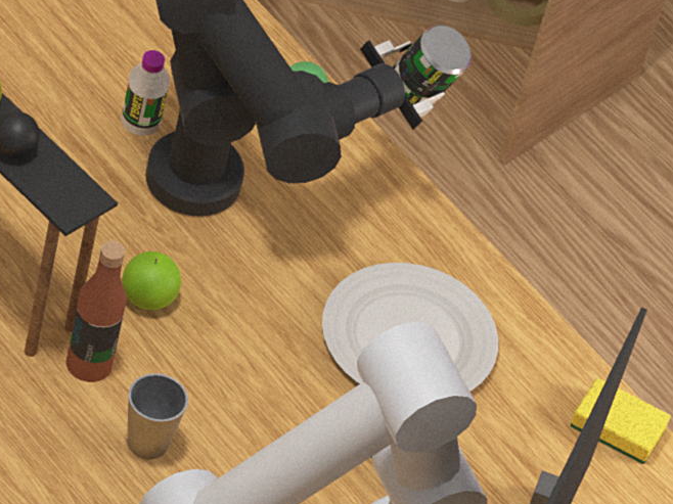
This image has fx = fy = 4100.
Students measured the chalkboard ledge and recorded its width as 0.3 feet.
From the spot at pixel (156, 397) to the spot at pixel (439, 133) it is 5.3 feet.
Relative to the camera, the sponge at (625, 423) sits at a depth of 17.5 feet.
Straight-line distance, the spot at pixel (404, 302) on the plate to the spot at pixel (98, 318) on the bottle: 1.6 feet.
